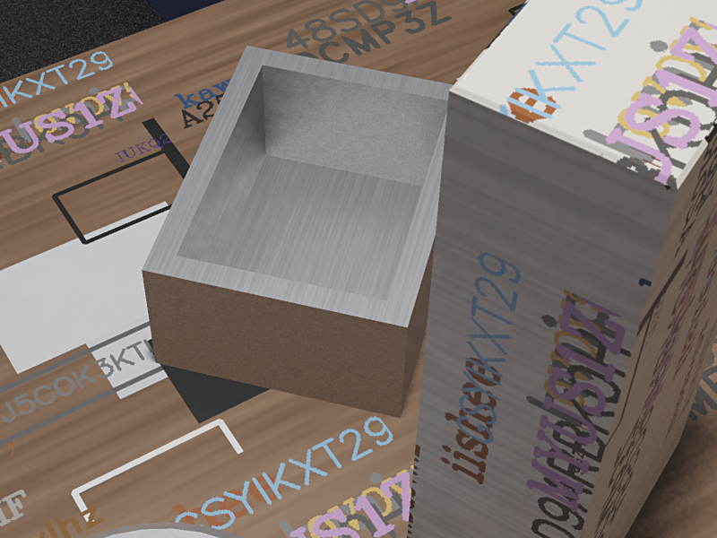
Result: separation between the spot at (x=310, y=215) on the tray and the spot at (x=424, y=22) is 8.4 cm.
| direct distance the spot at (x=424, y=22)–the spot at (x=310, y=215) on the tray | 8.4 cm |
